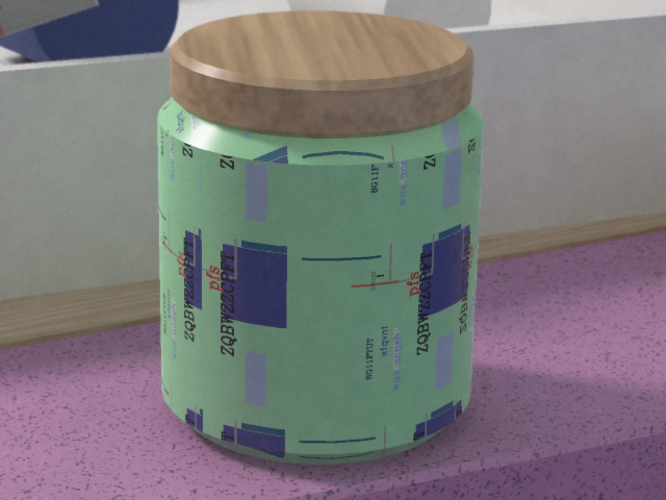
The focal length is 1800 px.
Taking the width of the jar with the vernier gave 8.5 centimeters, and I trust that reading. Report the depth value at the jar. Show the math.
Actual span = 8.5 cm (given)
Edge pixels: (159, 237), (478, 237)
Span in pixels = 478 - 159 = 319 px
Depth = focal length * actual span / span in pixels = 1800 * 8.5 / 319 = 48.0 cm
